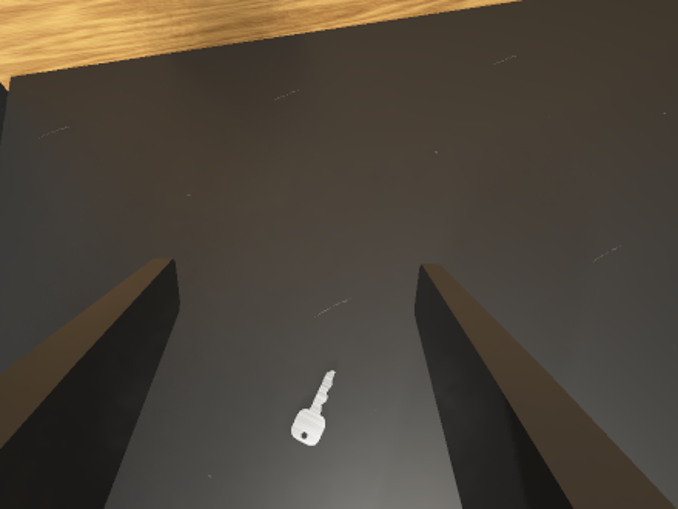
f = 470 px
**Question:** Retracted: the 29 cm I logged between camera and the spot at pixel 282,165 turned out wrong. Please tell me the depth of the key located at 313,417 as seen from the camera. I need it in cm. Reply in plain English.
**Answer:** I'd estimate 29.3 cm.

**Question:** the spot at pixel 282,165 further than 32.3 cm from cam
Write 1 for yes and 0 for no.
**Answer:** 1

